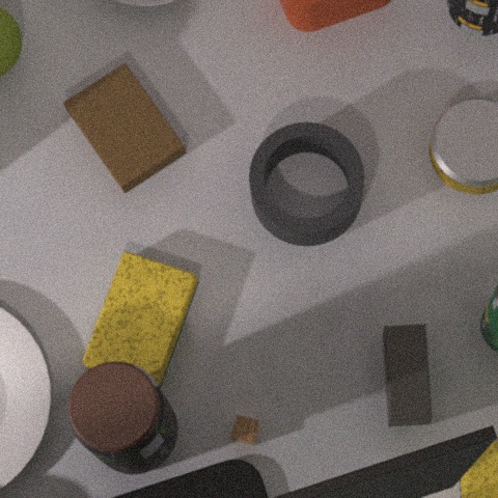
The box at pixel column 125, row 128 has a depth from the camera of 1.4 m.
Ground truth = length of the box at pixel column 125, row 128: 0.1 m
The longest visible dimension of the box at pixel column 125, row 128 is 0.1 m.
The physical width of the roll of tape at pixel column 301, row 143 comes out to 0.1 m.
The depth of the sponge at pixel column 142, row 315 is 1.4 m.
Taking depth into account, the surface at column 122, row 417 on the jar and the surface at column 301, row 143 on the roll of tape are 0.3 m apart.
